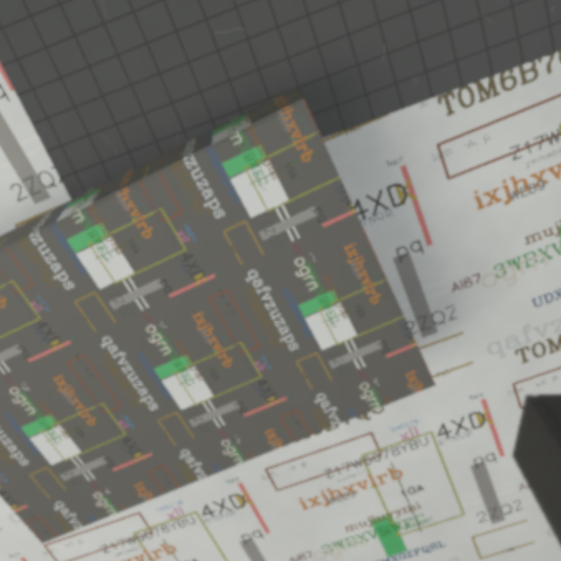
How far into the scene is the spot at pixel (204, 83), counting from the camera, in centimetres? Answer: Approx. 27 cm.
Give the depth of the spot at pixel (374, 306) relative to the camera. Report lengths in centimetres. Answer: Approx. 30 cm.
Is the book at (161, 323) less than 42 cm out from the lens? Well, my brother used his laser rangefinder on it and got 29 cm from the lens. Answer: Yes.
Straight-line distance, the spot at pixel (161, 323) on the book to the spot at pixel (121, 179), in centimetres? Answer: Approx. 7 cm.
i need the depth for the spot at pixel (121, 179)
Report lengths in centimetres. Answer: Approx. 27 cm.
